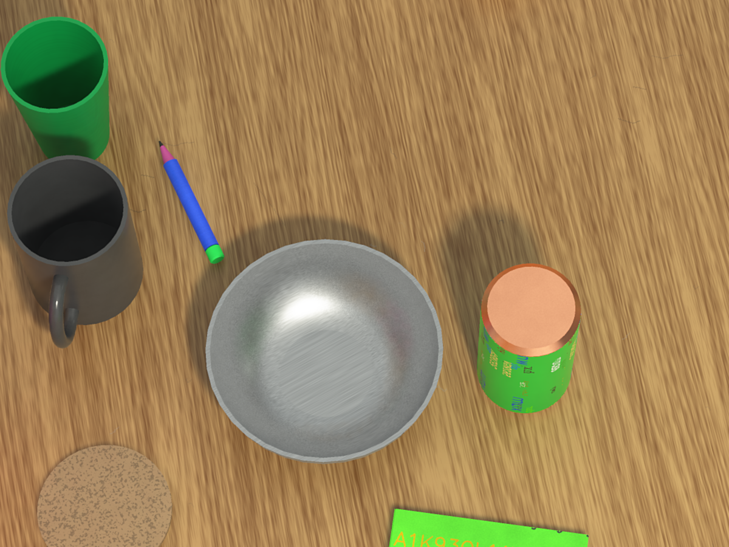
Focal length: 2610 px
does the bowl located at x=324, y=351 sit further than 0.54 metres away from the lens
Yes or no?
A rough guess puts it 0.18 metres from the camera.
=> yes
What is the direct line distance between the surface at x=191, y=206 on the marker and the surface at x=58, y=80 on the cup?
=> 0.13 metres
